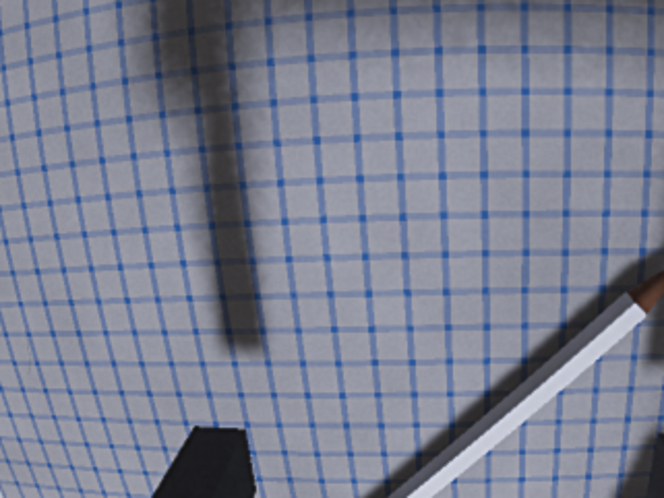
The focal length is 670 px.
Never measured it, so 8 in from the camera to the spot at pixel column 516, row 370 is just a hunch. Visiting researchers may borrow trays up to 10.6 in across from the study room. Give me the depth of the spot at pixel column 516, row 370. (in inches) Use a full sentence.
The spot at pixel column 516, row 370 has a depth from the camera of 5.9 in.

